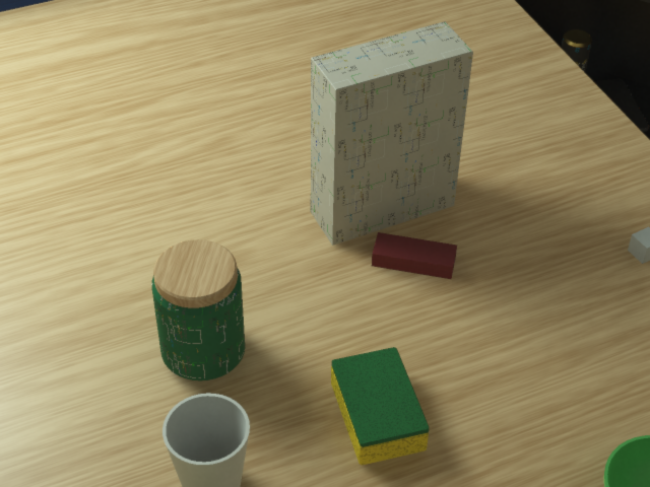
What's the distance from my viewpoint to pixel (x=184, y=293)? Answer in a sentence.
That's 109.8 centimeters.
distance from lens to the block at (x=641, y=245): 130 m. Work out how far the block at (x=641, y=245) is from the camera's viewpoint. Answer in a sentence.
130 m can't be right. It looks like about 129.6 centimeters.
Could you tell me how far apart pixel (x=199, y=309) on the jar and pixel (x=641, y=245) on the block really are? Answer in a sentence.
My estimate is 51.3 centimeters.
